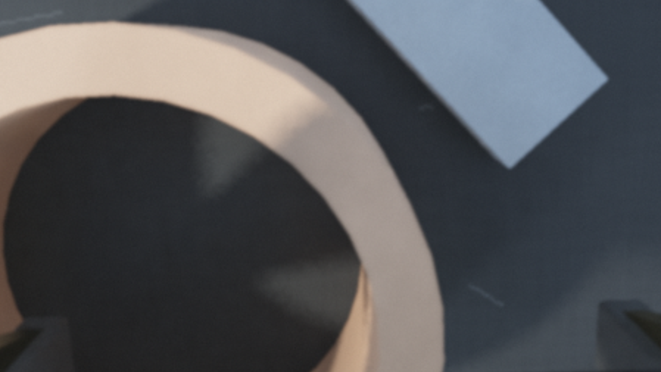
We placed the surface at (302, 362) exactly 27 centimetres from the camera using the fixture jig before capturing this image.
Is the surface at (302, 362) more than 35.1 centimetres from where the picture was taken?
nope
